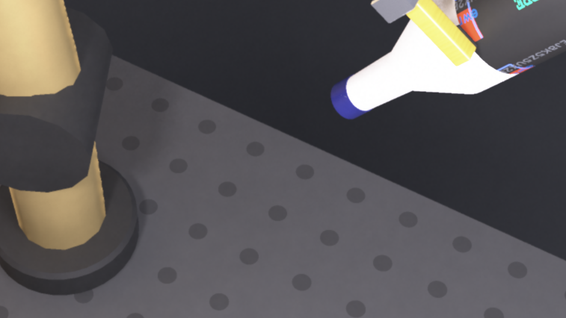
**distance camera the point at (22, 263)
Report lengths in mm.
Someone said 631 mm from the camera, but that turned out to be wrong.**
approx. 1027 mm

